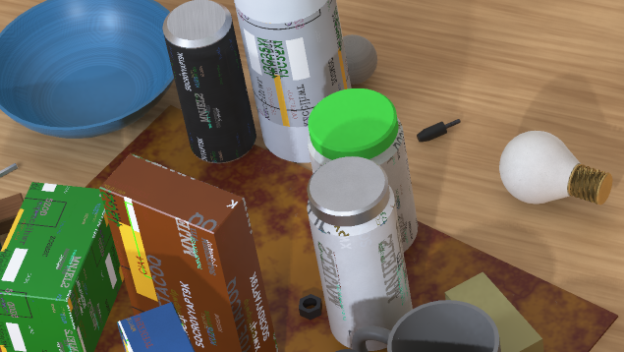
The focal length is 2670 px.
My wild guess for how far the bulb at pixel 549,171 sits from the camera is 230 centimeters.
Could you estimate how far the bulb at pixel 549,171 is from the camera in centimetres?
199 centimeters
